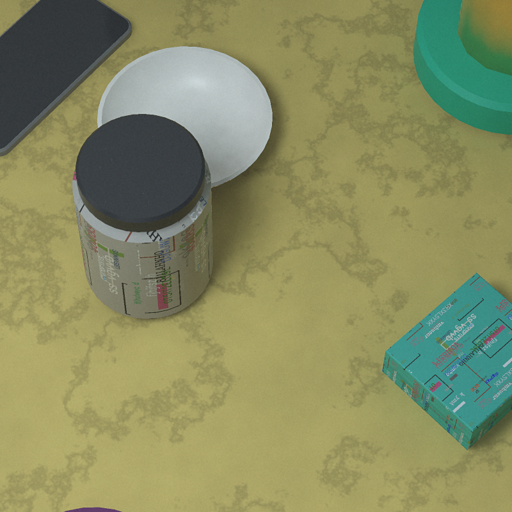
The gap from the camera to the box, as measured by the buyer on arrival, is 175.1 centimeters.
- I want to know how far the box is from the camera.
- 175.1 centimeters.
